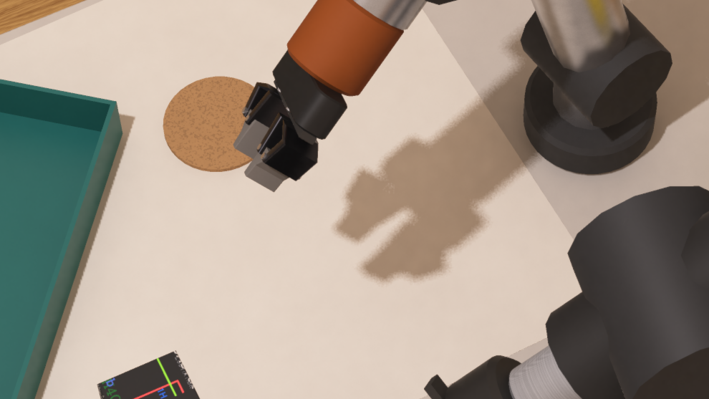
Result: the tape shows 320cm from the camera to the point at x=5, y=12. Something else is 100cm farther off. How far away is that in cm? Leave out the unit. 420
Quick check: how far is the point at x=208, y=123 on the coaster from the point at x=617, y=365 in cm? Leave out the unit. 60
